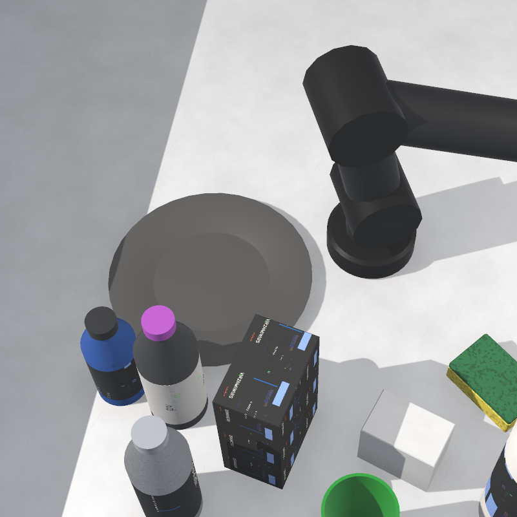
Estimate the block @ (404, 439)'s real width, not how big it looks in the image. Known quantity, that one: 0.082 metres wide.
0.082 metres
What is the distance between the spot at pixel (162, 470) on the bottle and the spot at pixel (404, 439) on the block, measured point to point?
Roughly 0.241 metres
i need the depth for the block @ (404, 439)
Roughly 0.952 metres
